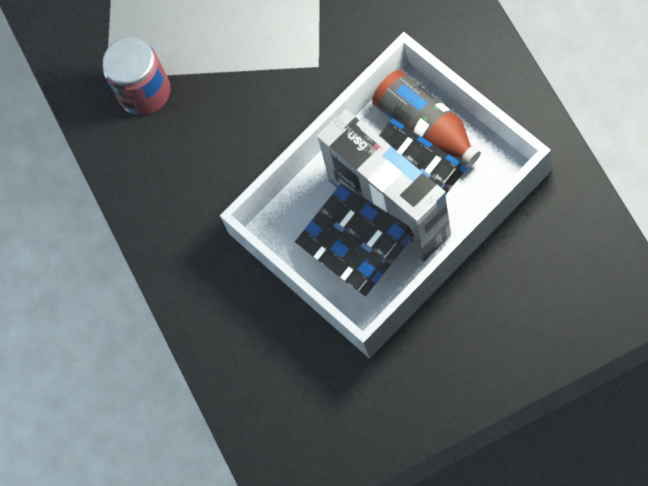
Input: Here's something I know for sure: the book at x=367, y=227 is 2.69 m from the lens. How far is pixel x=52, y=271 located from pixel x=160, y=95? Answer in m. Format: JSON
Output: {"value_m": 0.94}
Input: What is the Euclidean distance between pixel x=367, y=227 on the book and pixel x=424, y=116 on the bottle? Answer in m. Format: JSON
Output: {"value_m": 0.18}
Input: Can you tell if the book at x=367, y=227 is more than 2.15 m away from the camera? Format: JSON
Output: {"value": true}
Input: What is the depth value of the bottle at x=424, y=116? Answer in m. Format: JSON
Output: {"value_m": 2.74}
